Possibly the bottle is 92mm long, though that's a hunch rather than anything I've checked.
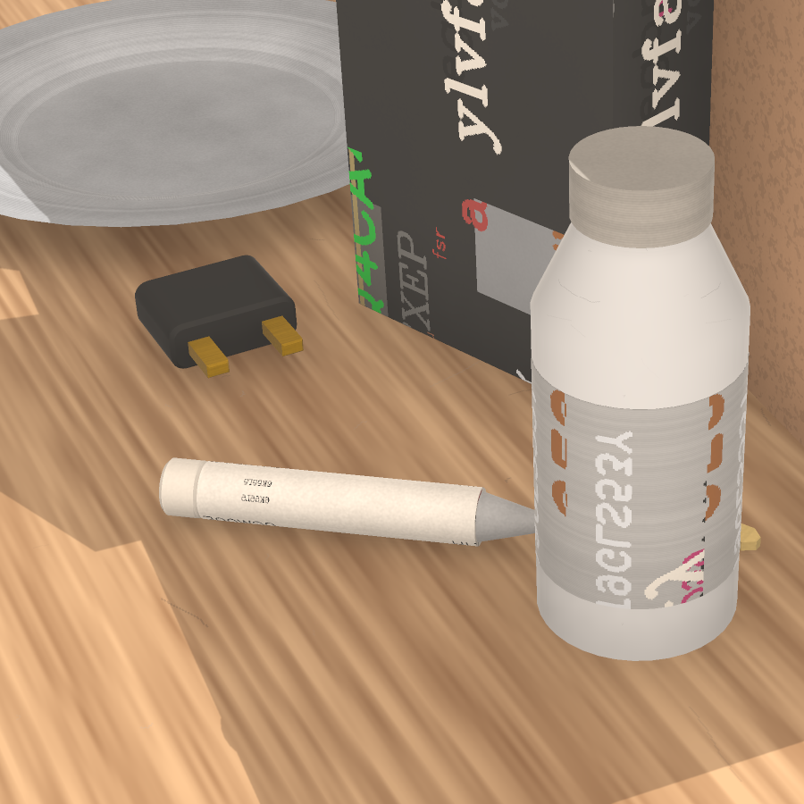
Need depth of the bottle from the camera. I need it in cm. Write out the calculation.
Physical span ≈ 12.1 cm
Edge pixels: (640, 126), (640, 660)
Apparent span = 660 − 126 = 534 px
Focal length ≈ 2040 px
Depth = focal length × physical span / apparent span = 2040 × 12.1 / 534 = 46.2 cm
